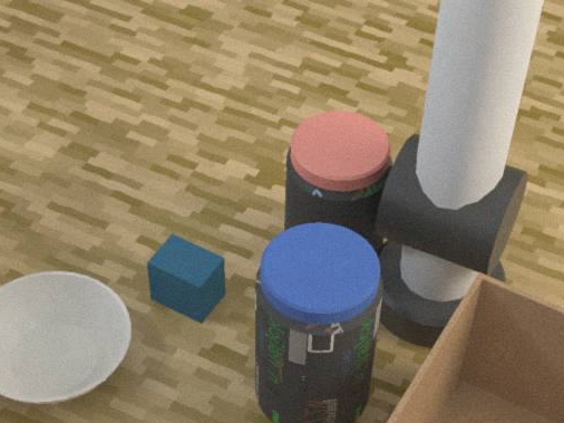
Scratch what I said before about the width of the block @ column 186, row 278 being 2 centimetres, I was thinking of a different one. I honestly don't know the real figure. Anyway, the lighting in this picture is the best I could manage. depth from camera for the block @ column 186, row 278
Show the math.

Physical span ≈ 6.7 cm
Edge pixels: (149, 260), (223, 296)
Span in the image = sqrt((223 - 149)^2 + (296 - 260)^2) = 82 px
Focal length ≈ 1160 px
Depth = focal length * physical span / span in the image = 1160 * 6.7 / 82 = 94.8 cm
